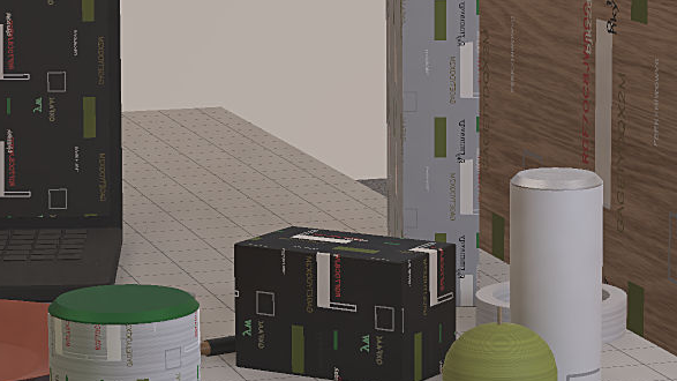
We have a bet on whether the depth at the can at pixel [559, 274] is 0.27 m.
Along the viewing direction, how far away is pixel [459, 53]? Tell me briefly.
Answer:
It's about 1.76 m away.
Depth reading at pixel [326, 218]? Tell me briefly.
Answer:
It's 2.11 m away.
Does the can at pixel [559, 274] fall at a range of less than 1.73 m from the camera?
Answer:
Yes.
